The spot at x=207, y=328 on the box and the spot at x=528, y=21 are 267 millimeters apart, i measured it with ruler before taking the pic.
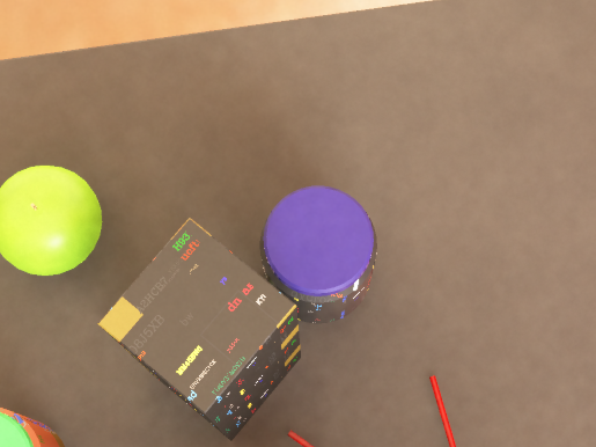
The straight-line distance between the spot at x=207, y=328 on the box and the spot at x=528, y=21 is 267 millimeters.
